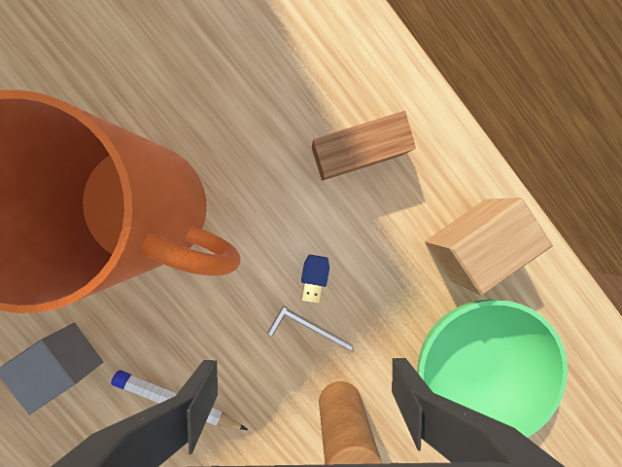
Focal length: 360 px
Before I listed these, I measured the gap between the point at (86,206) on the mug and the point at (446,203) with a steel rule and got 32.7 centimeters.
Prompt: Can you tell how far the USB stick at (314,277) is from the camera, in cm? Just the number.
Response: 32.9

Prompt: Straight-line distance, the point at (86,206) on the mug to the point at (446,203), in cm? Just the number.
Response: 32.7

